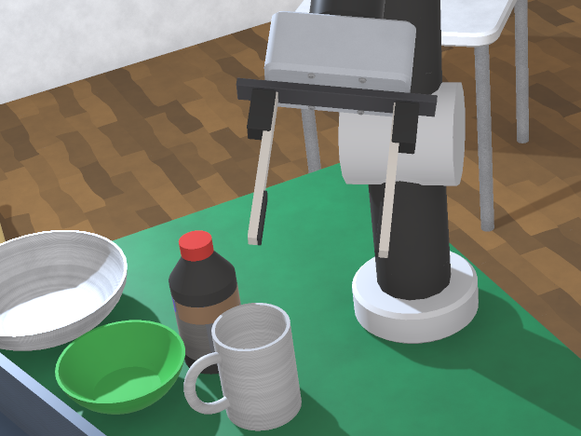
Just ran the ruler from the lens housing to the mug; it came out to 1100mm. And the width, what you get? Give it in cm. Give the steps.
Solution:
Depth = 110.0 cm (your figure)
Opposite edges: (185, 376), (295, 361)
Size in pixels = sqrt((295 - 185)^2 + (376 - 361)^2) = 111 px
Focal length: about 1300 px
Physical size = depth * size in pixels / focal length = 110.0 * 111 / 1300 = 9.4 cm
